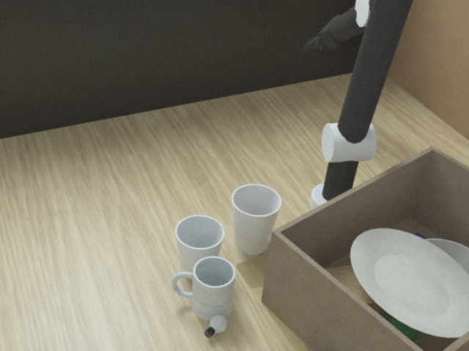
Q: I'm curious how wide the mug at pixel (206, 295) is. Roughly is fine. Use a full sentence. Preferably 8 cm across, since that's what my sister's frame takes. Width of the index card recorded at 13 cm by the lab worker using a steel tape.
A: The width across the mug at pixel (206, 295) works out to 9 cm.
